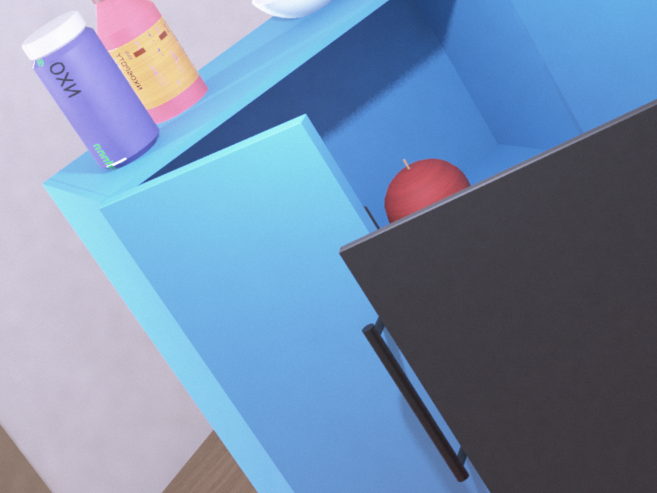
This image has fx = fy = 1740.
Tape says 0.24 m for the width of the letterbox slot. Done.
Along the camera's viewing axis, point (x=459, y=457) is 1.42 m out.
